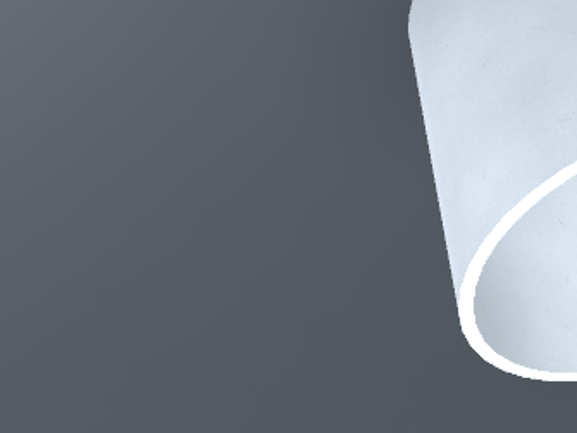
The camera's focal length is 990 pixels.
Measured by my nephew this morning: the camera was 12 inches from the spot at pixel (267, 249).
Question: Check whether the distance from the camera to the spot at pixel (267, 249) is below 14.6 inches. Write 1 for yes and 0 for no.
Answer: 1

